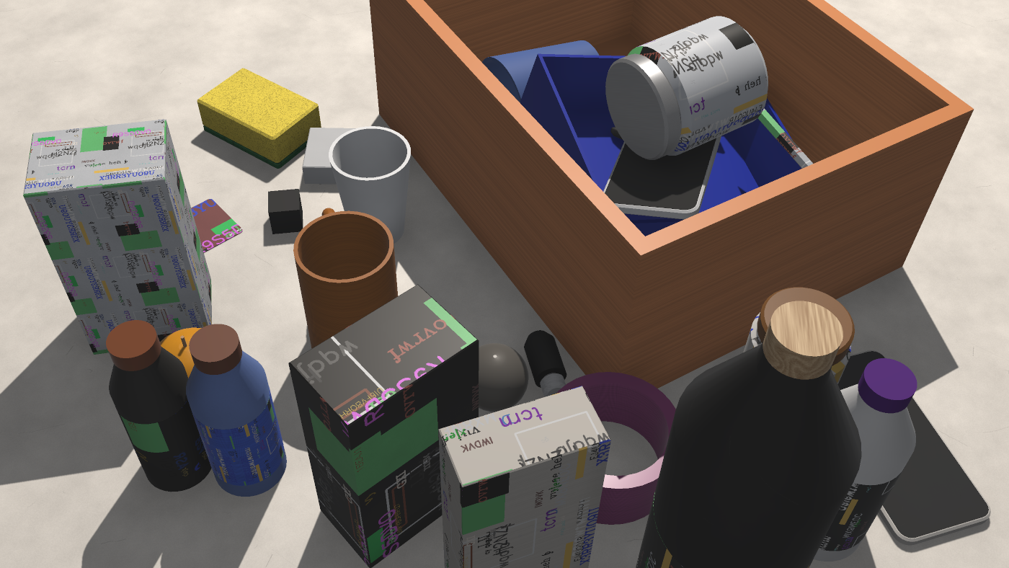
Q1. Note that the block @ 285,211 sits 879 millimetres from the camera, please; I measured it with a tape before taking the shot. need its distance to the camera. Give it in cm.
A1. 87.9 centimetres

